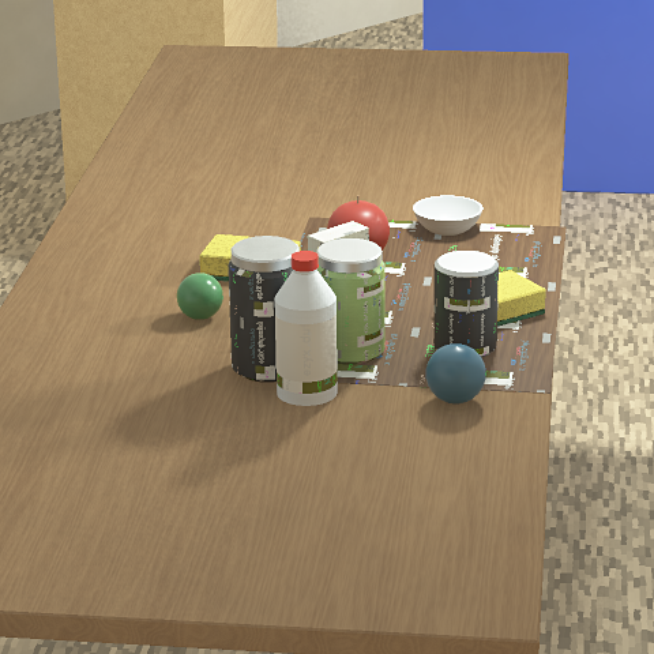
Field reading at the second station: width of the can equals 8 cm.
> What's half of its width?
4 cm
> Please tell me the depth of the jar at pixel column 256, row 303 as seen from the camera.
272 cm
